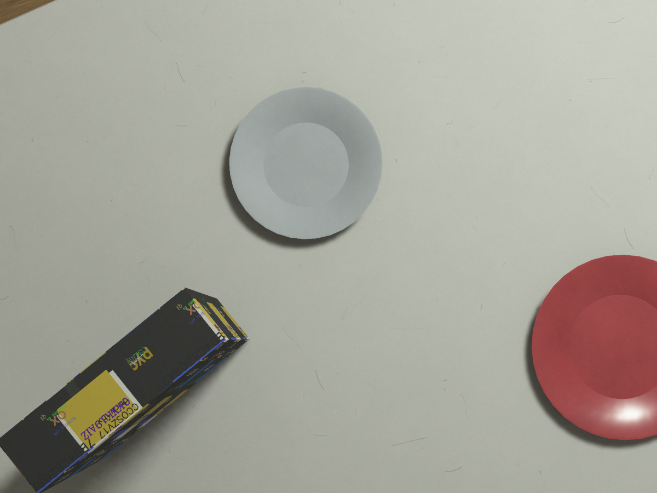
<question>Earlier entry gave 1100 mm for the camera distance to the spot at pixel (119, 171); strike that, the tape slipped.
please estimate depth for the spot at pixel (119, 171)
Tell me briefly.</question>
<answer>Around 1281 mm.</answer>
